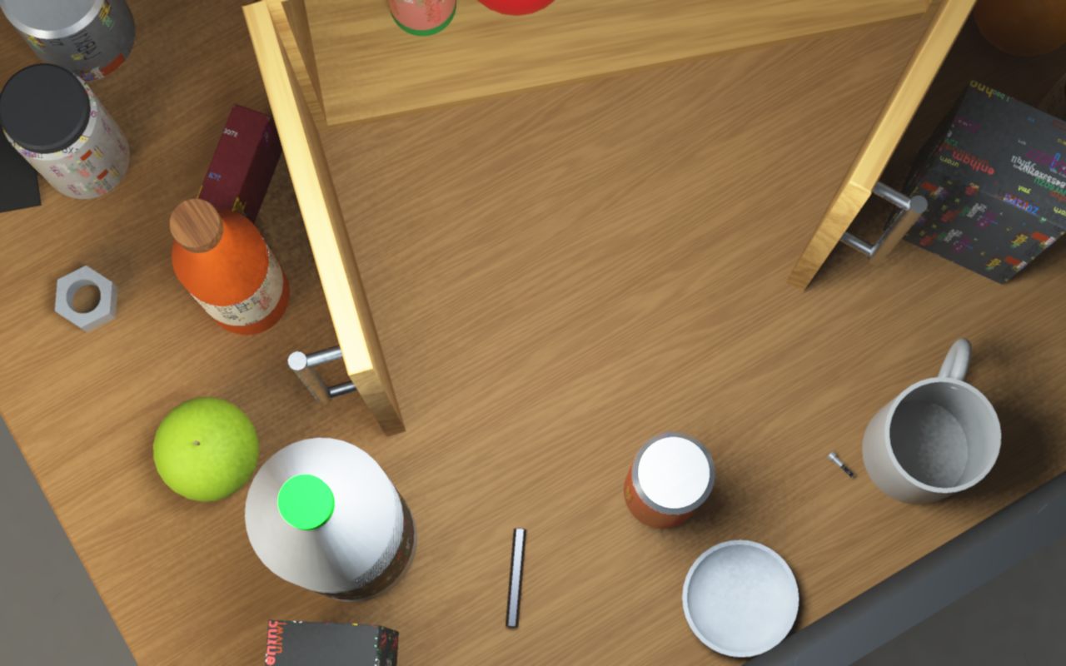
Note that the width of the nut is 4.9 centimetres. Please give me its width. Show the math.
Actual span ≈ 4.9 cm (given)
No estimate is needed, so the answer is 4.9 cm.
